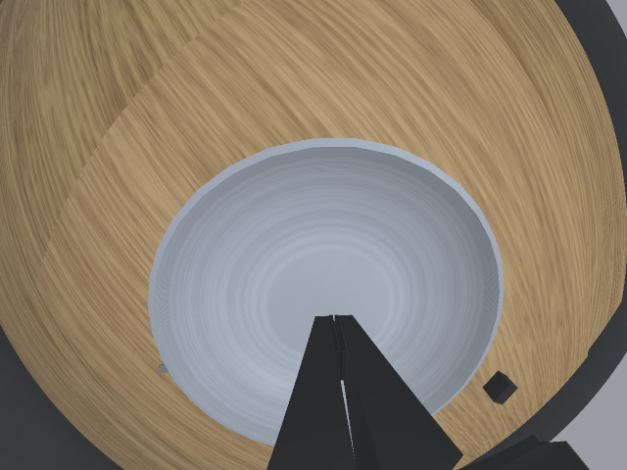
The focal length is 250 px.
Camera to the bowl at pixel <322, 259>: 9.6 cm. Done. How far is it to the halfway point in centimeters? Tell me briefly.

Going by the figure you gave, it's 4.8 cm.

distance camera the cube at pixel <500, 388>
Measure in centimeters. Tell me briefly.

10.8 cm.

